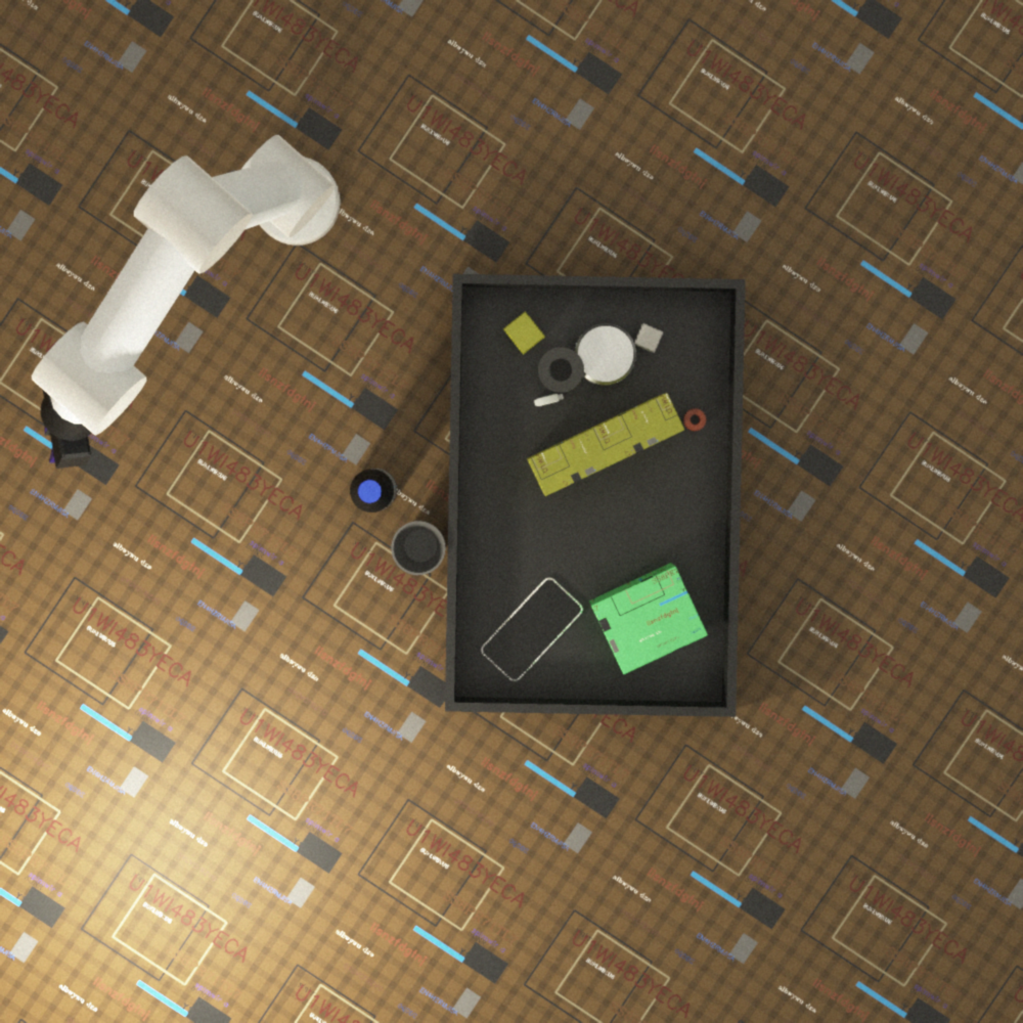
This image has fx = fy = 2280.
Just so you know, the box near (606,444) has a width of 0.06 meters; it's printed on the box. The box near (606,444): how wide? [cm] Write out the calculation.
Real size = 6.0 cm, as given
Answer: 6.0 cm
